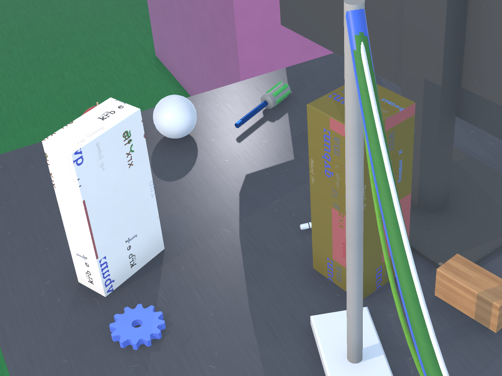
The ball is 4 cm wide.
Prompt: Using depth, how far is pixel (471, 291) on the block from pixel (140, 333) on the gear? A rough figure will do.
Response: 23 cm

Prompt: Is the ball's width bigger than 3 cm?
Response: yes

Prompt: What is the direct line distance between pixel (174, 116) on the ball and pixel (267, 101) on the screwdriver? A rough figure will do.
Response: 10 cm

